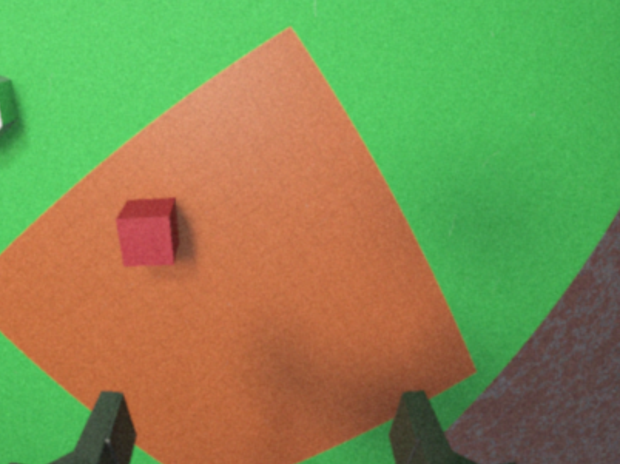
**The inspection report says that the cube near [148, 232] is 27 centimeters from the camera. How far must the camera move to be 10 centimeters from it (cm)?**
17 centimeters.

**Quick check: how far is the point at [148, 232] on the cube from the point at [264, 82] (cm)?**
13 centimeters.

